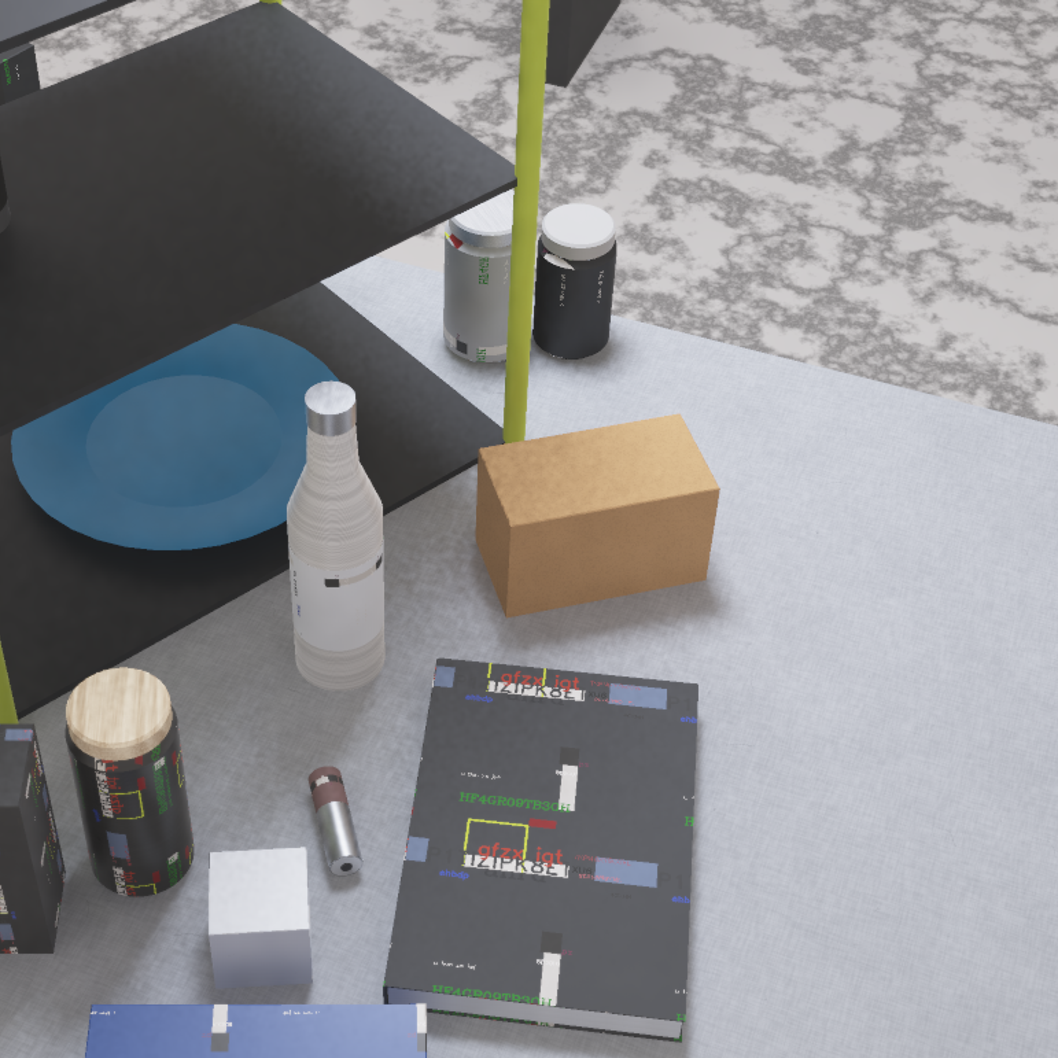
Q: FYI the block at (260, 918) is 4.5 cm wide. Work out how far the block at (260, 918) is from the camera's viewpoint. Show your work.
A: True size ≈ 4.5 cm (given)
Edges: (209, 920), (309, 915)
Size in pixels = √((309 - 209)² + (920 - 915)²) = 100 px
Focal length ≈ 1970 px
Depth = focal length × true size / size in pixels = 1970 × 4.5 / 100 = 88.7 cm
